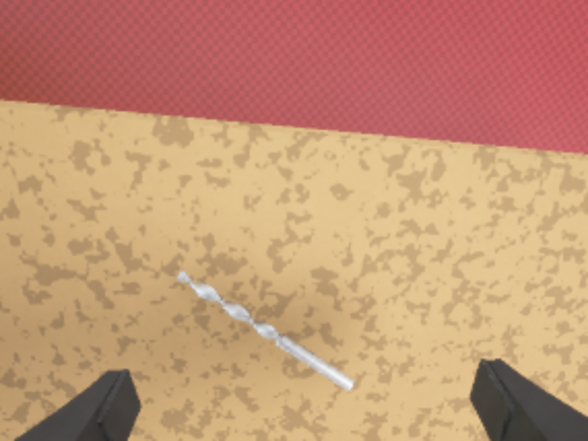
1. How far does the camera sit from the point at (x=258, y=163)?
5in.
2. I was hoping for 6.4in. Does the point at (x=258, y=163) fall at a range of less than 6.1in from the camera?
Yes.
